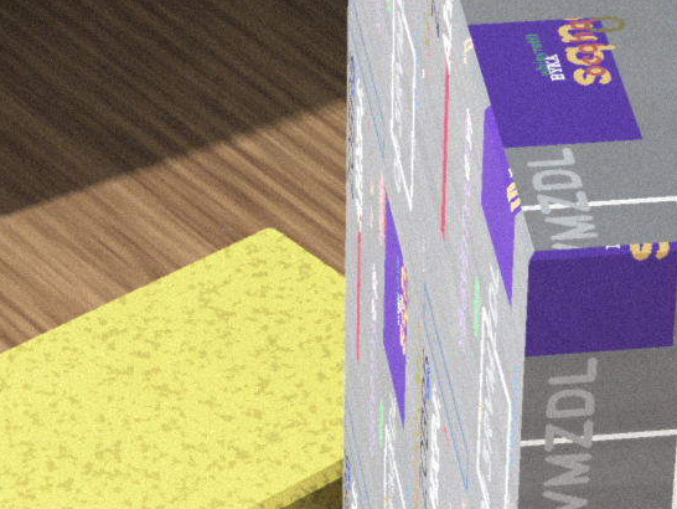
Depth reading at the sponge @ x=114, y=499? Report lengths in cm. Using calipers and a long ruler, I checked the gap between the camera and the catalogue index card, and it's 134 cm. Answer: 66.8 centimeters.
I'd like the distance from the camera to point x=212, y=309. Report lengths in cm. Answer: 71.5 centimeters.
